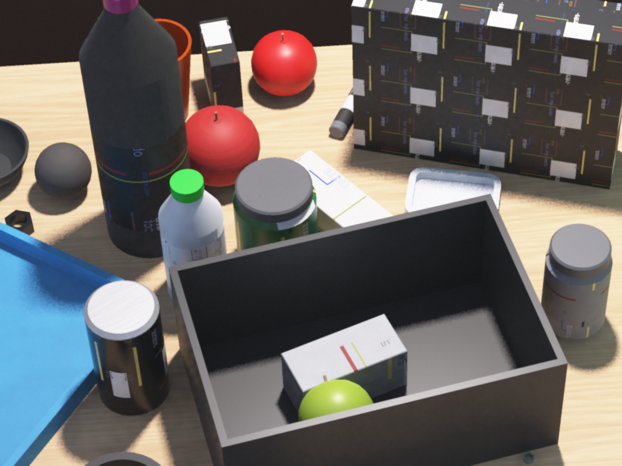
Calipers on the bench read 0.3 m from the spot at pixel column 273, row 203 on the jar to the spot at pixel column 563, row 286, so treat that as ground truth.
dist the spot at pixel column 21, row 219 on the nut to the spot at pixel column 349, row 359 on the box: 0.4 m
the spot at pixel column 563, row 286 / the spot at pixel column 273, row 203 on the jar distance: 0.3 m
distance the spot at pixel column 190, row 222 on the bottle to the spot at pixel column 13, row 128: 0.3 m
